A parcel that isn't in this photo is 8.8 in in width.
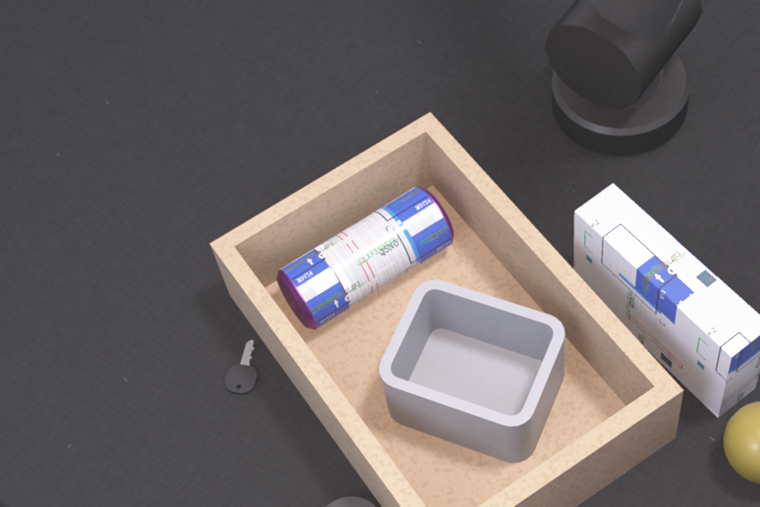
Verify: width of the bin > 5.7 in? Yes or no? no
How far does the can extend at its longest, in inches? Estimated 5.4 in.
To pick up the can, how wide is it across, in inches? Maybe 2 in.
